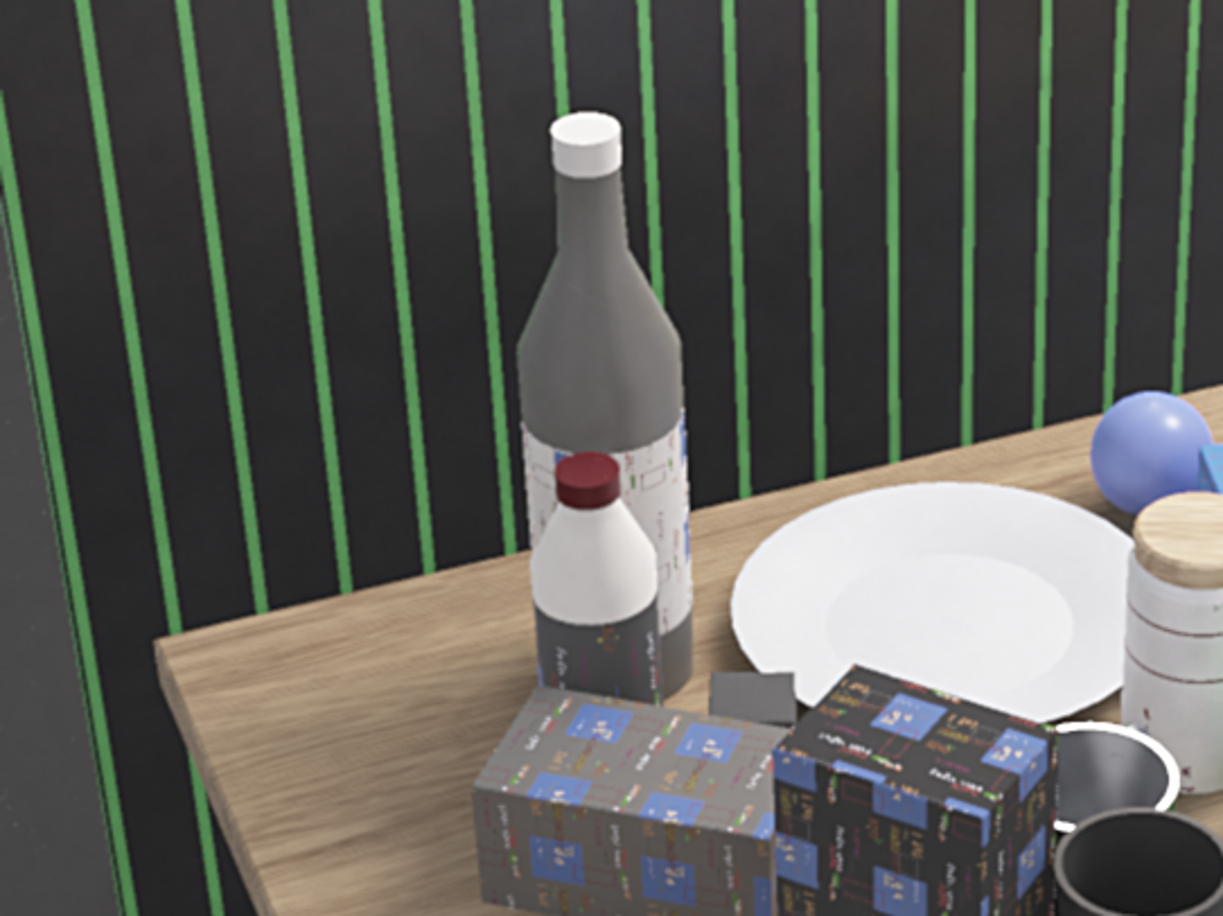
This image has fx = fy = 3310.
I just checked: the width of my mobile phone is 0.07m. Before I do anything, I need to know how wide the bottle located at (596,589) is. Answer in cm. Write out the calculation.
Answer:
Distance: about 151.8 cm
Endpoints: (534, 583), (655, 576)
Size in the image = sqrt((655 - 534)^2 + (583 - 576)^2) = 121 px
True size = distance * size in the image / focal length = 151.8 * 121 / 3310 = 5.5 cm
